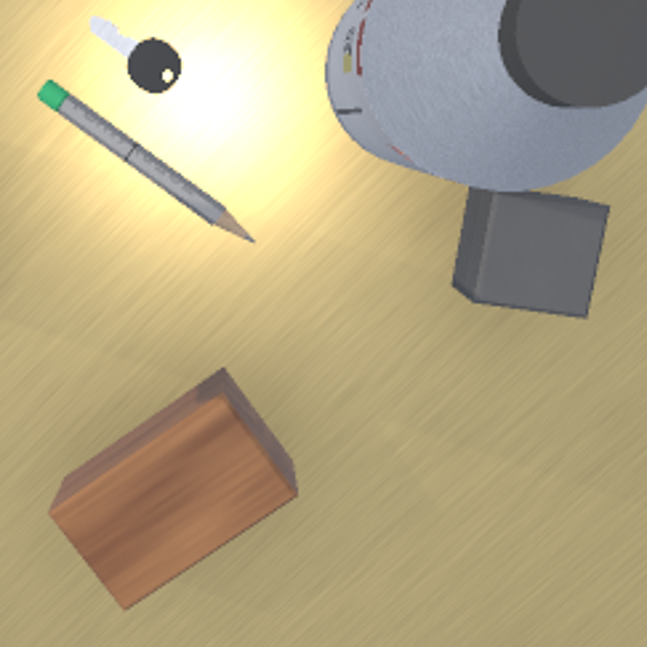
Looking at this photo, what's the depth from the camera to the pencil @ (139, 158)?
roughly 36.5 centimeters

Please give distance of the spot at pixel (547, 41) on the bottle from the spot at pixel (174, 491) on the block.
roughly 21.9 centimeters

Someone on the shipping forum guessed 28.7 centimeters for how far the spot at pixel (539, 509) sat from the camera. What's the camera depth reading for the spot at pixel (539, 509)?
roughly 41.4 centimeters

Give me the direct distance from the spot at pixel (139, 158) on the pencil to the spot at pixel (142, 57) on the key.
roughly 3.7 centimeters

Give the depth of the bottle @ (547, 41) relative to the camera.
roughly 19.6 centimeters

